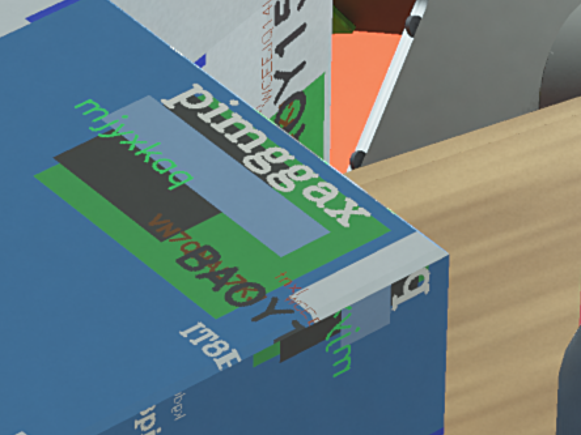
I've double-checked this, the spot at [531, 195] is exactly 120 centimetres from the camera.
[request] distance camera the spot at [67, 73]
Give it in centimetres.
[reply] ~81.1 cm
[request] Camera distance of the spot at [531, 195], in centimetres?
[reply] 120 cm
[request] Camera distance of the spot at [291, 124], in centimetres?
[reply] ~94.8 cm
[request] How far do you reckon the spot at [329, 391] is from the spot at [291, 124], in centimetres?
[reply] ~17.3 cm
